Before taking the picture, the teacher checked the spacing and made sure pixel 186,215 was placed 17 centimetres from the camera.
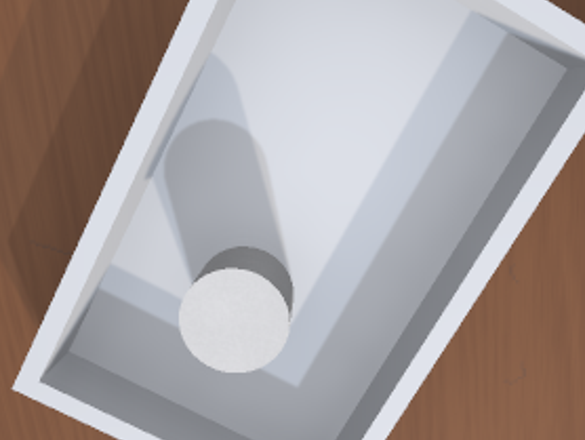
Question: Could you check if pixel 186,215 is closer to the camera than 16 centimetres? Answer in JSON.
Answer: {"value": false}

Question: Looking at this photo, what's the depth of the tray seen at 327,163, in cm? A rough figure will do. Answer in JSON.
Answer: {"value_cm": 17}

